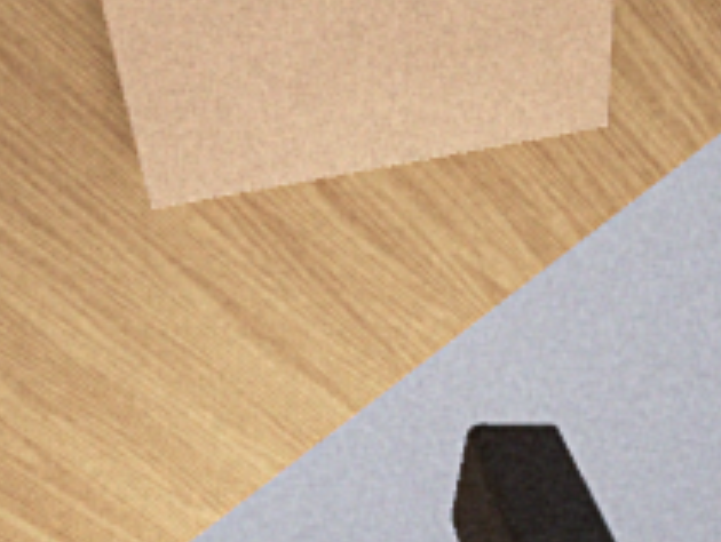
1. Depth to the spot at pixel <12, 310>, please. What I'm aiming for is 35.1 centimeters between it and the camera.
42 centimeters from the camera.
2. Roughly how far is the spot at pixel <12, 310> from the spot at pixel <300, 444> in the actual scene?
The distance is about 15.9 centimeters.
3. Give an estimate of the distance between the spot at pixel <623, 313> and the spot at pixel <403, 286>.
That's roughly 101.2 centimeters.
